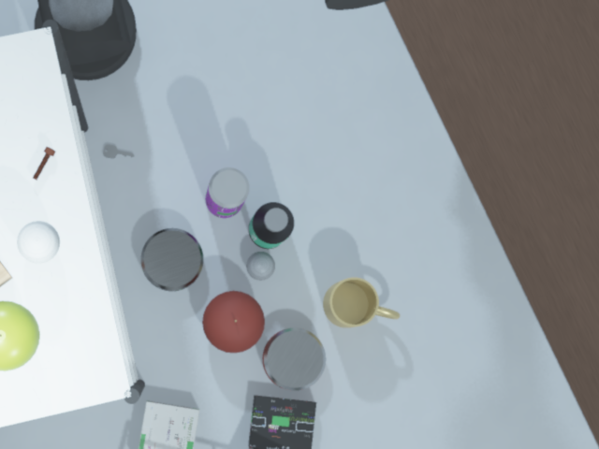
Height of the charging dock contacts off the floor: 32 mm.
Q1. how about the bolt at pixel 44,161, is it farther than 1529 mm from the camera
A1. No

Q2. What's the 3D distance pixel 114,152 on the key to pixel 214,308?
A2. 265 mm

